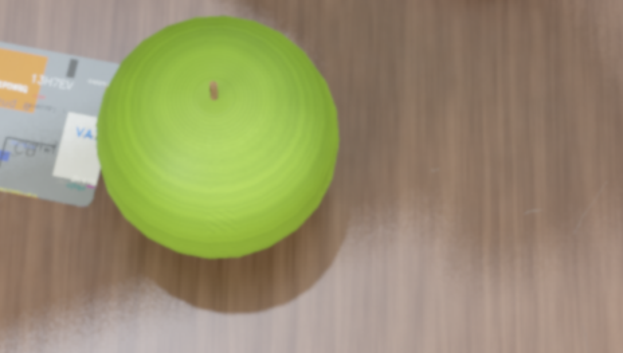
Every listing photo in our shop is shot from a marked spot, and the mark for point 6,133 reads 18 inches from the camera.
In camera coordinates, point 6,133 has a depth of 18 inches.
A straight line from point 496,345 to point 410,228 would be 1.5 inches long.
